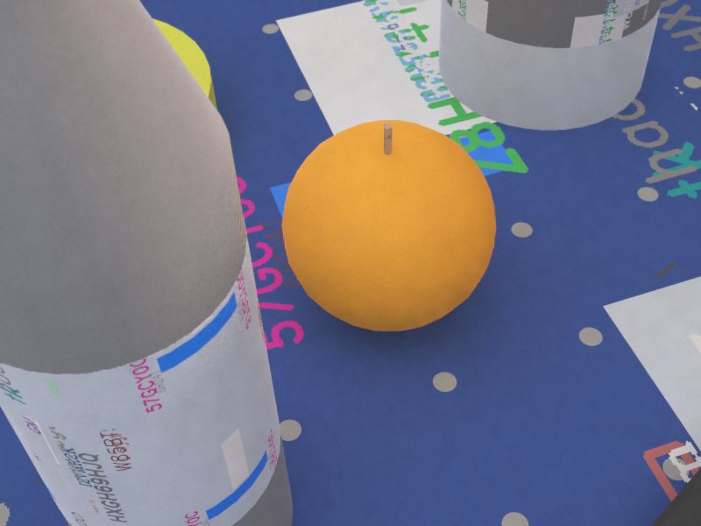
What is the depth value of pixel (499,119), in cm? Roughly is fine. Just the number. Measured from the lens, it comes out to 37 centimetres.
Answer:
37
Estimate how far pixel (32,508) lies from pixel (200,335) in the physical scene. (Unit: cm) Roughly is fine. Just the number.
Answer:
13
